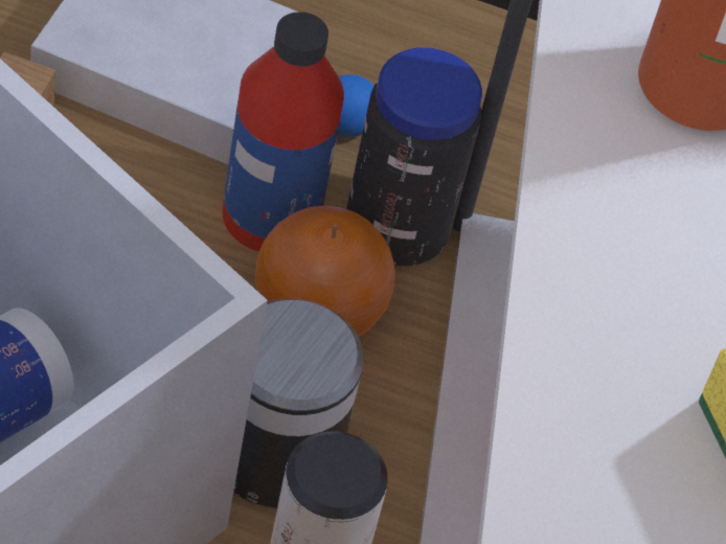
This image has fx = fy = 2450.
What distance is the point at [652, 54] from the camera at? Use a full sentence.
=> The distance between the lens and the point at [652, 54] is 118.5 cm.
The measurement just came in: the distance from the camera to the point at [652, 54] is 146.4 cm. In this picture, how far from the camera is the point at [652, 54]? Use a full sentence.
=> Along the camera's viewing axis, the point at [652, 54] is 146.4 cm out.
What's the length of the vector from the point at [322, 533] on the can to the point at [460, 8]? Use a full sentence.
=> Taking depth into account, the point at [322, 533] on the can and the point at [460, 8] are 62.9 cm apart.
